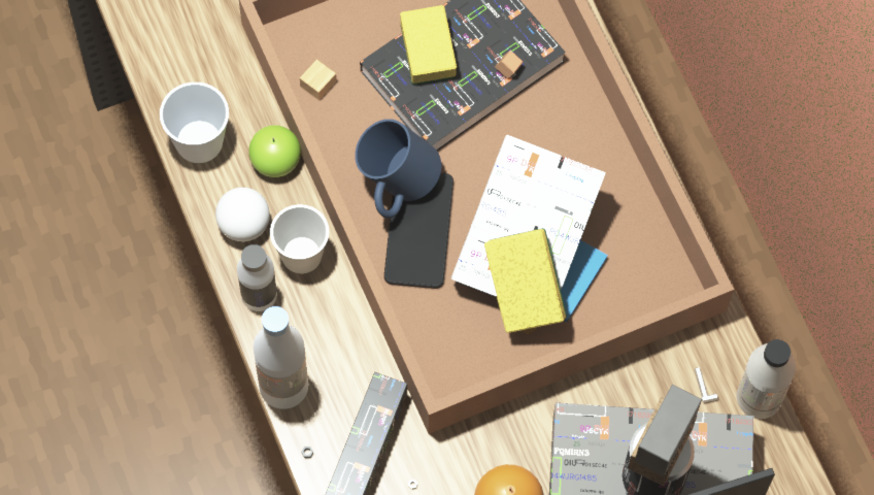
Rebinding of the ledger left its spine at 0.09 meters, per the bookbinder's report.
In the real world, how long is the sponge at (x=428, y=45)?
0.09 meters
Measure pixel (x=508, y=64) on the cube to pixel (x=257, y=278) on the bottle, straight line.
0.43 meters
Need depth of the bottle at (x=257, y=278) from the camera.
3.05 meters
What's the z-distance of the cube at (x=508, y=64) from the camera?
3.21 meters
